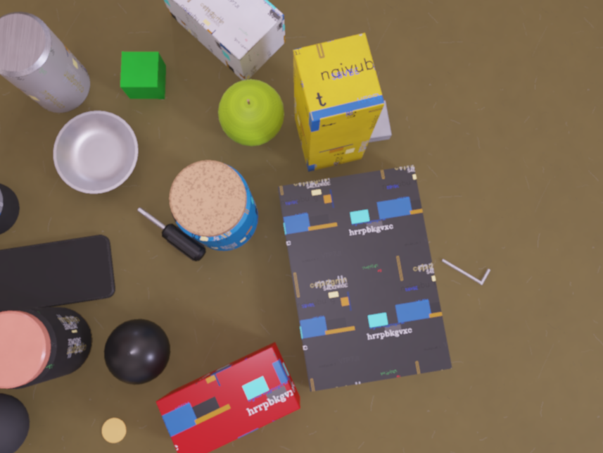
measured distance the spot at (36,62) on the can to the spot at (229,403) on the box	374 mm
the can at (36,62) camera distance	596 mm
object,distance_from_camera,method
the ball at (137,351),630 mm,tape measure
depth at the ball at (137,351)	630 mm
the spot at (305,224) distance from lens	682 mm
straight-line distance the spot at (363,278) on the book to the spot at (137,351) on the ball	246 mm
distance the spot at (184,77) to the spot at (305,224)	230 mm
